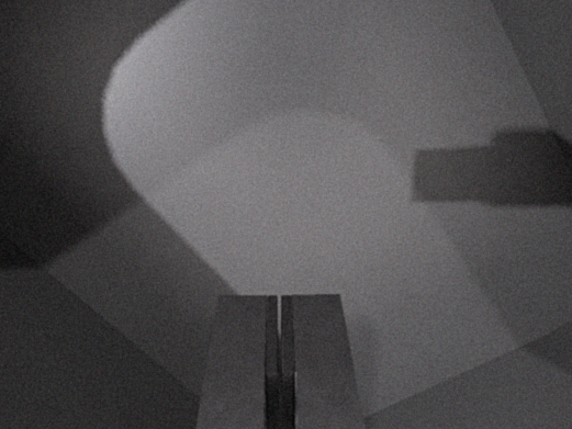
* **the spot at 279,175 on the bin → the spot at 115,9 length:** 6.5 cm
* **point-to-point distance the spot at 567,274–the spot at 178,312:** 14.1 cm
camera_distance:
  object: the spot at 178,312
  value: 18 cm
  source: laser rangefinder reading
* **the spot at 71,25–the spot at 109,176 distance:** 4.5 cm
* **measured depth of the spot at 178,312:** 18 cm
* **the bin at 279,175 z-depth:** 15.2 cm
